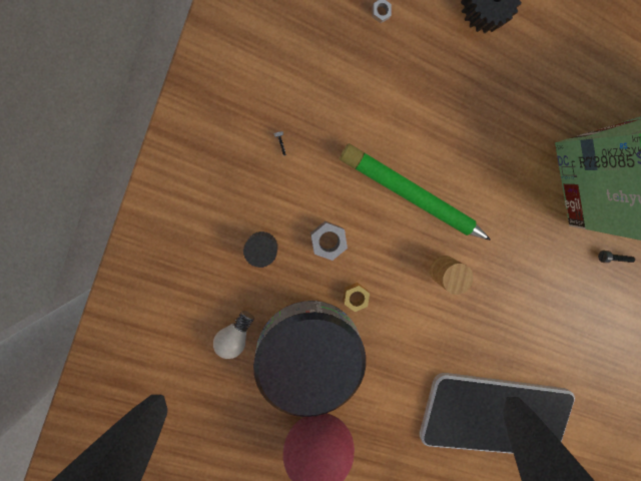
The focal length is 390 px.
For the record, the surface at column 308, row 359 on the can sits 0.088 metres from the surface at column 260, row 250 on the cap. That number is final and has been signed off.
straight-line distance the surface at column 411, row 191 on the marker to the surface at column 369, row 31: 0.122 metres
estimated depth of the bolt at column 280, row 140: 0.295 metres
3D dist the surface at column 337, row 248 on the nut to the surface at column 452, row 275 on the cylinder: 0.092 metres
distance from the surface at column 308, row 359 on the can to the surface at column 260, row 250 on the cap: 0.088 metres
